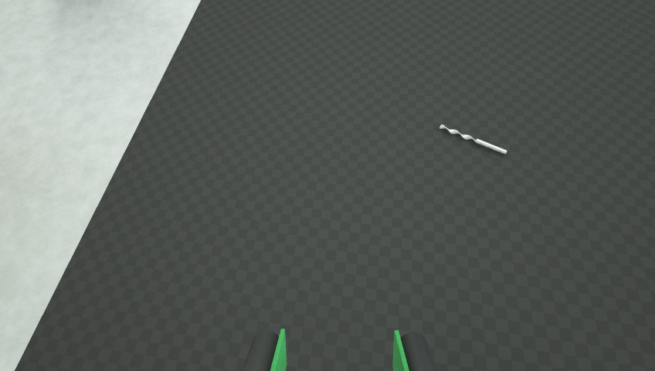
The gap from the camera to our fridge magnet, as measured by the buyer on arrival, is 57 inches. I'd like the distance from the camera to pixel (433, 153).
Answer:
12.9 inches, roughly.
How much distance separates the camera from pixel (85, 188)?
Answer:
Depth: 45.6 inches.
